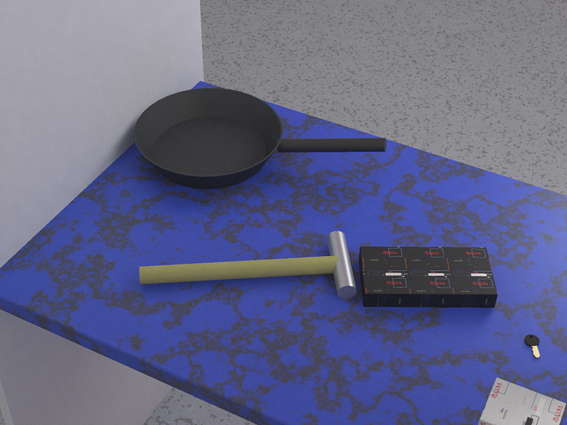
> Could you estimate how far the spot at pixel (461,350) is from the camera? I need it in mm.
1199 mm
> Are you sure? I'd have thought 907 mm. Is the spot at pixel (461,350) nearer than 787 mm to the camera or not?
no
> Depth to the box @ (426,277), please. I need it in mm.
1259 mm
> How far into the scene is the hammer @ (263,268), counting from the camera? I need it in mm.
1275 mm
